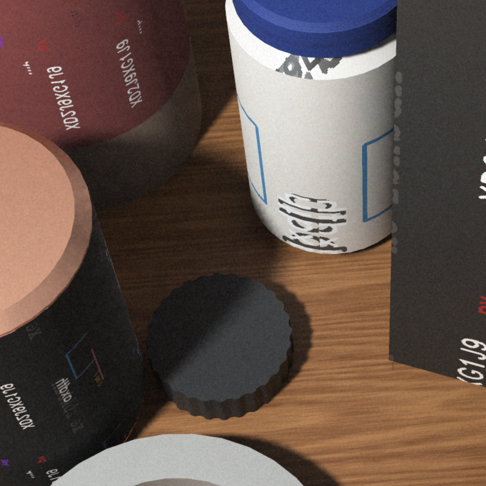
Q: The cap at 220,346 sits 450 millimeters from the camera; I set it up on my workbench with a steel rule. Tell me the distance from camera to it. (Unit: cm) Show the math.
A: Distance: about 45.0 cm (given)
So the depth is 45.0 cm.
